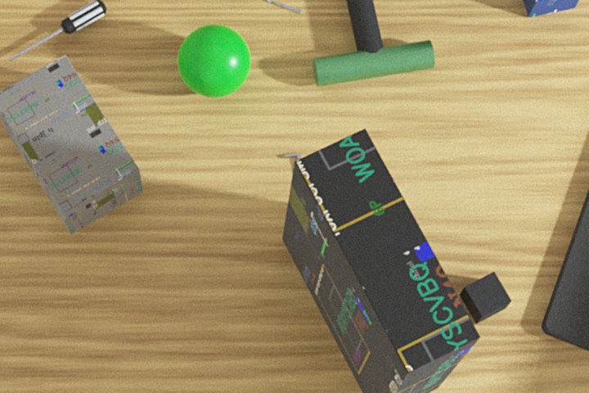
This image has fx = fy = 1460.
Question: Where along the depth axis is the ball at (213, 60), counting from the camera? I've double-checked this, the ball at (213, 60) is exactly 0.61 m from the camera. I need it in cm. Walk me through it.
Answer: Distance from the camera = 61.0 cm, as given
There's nothing to calculate: the depth is 61.0 cm.
